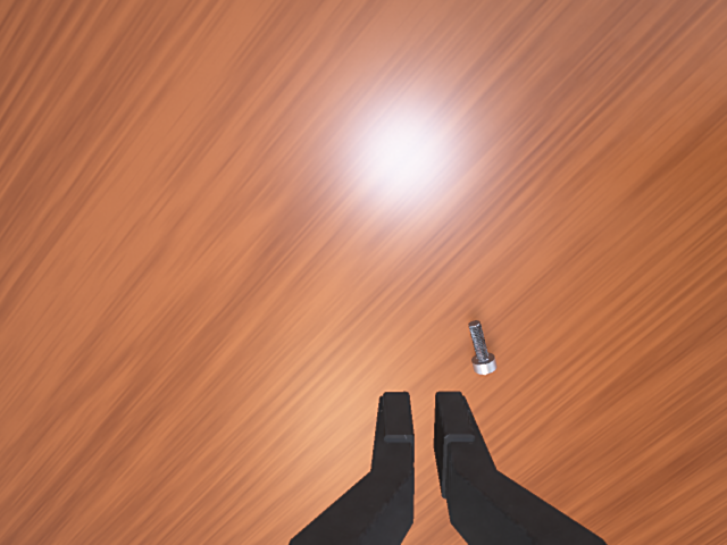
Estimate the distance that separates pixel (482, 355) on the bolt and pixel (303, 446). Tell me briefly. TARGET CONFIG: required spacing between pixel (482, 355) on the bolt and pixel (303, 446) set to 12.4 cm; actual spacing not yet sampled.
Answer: roughly 10.8 cm
